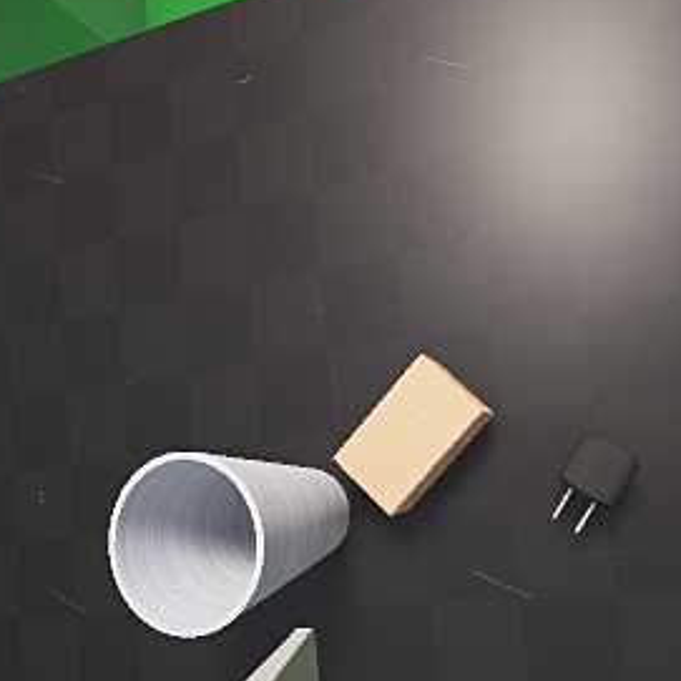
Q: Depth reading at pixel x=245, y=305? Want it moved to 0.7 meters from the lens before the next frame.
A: approximately 0.353 meters
